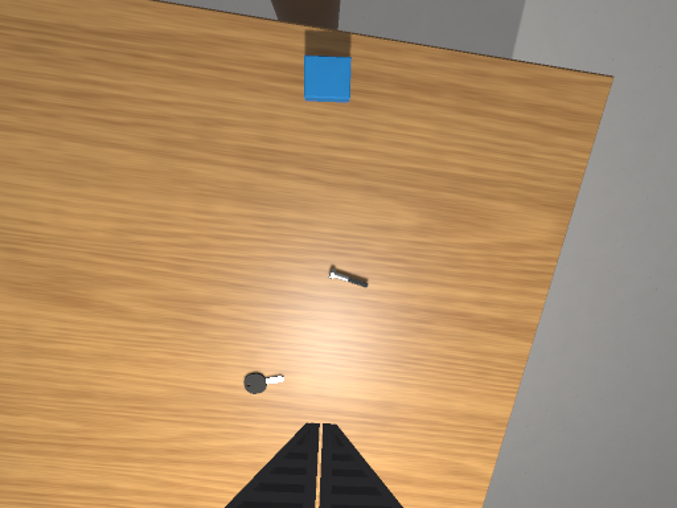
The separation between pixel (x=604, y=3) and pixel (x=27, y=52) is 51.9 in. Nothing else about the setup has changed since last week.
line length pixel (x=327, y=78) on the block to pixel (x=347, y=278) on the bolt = 6.7 in.
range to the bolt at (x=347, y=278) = 13.6 in.
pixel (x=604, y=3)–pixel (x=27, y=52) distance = 51.9 in.
